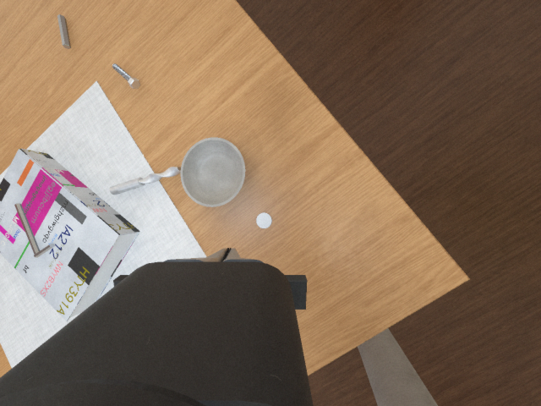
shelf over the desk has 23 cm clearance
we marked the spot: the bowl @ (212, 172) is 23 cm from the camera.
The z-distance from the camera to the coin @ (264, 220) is 22 cm.
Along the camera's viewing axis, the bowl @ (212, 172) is 23 cm out.
